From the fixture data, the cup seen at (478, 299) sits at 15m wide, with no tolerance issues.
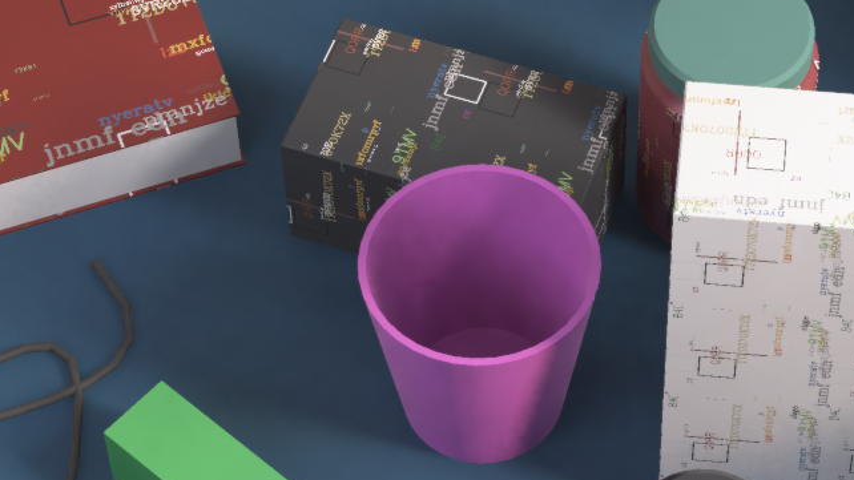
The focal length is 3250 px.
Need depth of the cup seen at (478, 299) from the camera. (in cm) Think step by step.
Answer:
15m can't be right, so I'll go by the picture.
Physical span ≈ 8.8 cm
Edge pixels: (381, 348), (600, 269)
Apparent span = √((600 - 381)² + (348 - 269)²) = 233 px
Distance from the camera = focal length × physical span / apparent span = 3250 × 8.8 / 233 = 122.7 cm
